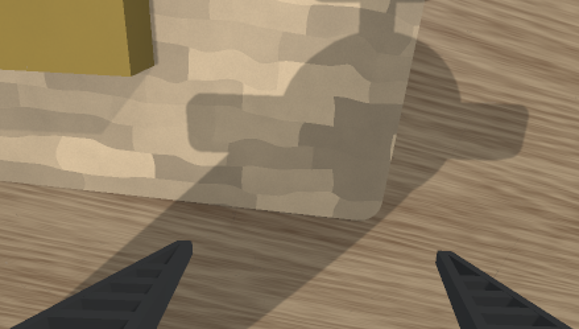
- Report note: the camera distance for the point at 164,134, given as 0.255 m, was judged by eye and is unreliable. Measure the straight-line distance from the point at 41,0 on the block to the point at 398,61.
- 0.148 m
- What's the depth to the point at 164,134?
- 0.226 m
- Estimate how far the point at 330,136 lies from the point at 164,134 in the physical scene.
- 0.082 m
